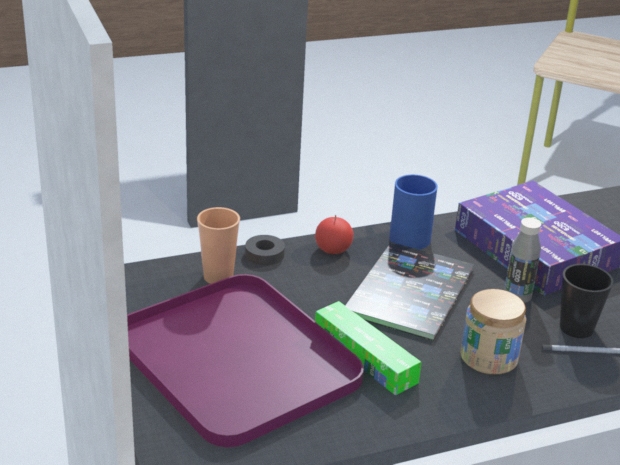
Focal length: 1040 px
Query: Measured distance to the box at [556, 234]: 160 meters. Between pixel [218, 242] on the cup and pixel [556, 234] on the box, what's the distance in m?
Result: 0.57 meters
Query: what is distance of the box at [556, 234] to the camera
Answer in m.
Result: It looks closer to 1.74 meters, so I'd double-check that 160 meters.
